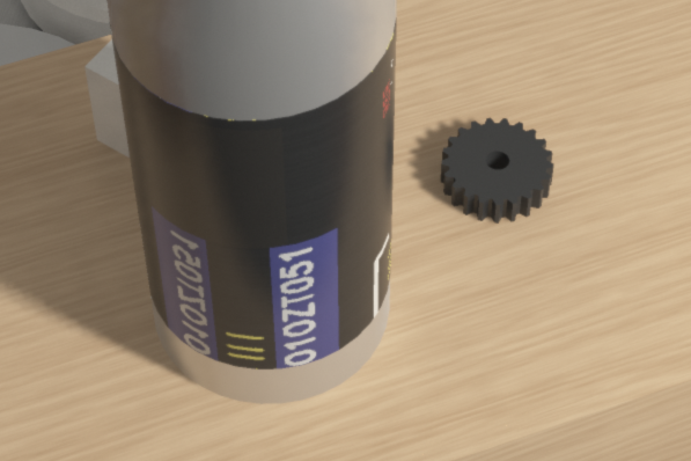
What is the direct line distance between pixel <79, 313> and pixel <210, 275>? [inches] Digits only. 2.6
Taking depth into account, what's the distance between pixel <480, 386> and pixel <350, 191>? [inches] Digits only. 3
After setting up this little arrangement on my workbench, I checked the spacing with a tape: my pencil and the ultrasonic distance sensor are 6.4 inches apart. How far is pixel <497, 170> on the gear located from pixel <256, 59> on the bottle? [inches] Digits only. 5.5
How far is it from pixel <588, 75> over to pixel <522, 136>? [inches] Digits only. 1.3
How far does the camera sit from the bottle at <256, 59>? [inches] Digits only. 13.8
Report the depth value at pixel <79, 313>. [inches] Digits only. 18.2
